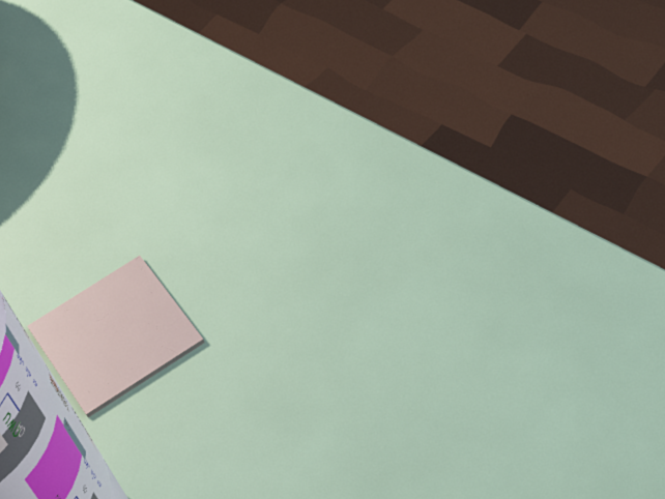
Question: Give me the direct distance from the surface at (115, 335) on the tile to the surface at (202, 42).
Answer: 16.9cm

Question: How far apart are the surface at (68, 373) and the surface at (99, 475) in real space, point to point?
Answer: 10.2cm

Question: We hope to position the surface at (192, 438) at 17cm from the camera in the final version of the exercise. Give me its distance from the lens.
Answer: 67.8cm

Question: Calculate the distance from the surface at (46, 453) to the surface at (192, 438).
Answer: 11.8cm

